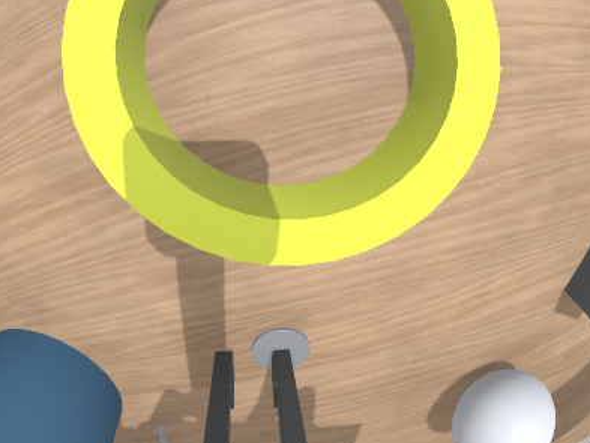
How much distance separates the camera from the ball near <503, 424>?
~124 mm
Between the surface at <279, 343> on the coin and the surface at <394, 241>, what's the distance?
~57 mm
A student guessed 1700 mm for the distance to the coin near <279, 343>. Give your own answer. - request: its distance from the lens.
~133 mm
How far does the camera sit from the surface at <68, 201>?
~100 mm
